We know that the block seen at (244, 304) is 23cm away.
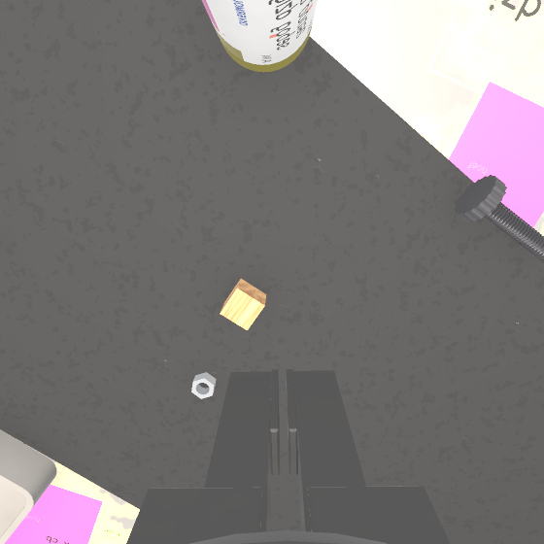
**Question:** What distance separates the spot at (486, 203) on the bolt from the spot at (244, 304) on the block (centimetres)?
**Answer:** 16

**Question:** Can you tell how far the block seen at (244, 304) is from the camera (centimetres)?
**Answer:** 23

